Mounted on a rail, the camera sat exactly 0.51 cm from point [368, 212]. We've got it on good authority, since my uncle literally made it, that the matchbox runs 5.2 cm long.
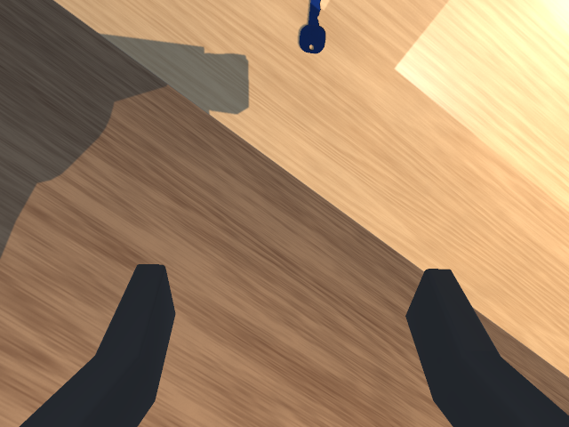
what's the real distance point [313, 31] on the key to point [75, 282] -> I'd say 24 cm.
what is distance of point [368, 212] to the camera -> I think there's been a mix-up: it looks like 34.7 cm, not 0.51 cm.
